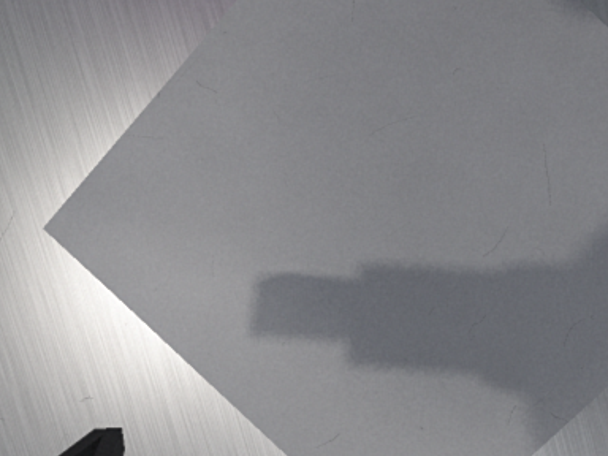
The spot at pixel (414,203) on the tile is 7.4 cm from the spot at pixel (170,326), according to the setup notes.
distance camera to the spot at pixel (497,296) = 18 cm.
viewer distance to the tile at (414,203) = 17.9 cm.
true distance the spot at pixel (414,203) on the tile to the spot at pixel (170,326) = 7.4 cm.
